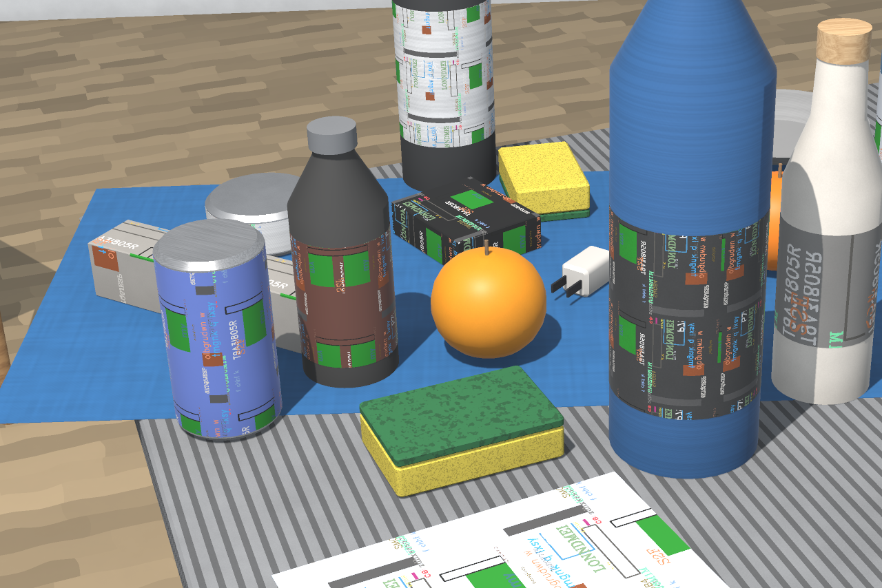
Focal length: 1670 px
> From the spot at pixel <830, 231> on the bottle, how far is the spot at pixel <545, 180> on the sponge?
335 mm
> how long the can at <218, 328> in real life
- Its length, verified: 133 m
That 133 m doesn't fit this picture. I'd estimate 133 mm.
